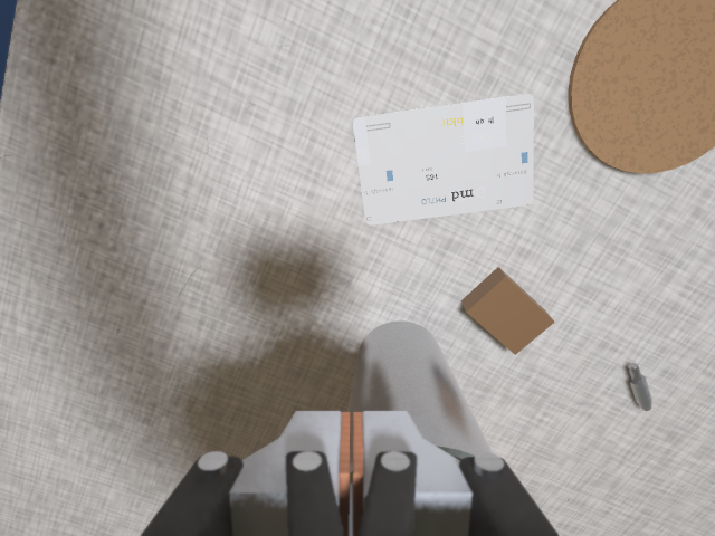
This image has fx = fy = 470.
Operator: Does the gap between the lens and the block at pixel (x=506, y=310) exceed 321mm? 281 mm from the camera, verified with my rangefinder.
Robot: no
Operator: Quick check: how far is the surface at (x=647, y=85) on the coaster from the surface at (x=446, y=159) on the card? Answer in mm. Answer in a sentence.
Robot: The vector from the surface at (x=647, y=85) on the coaster to the surface at (x=446, y=159) on the card has a length of 109mm.
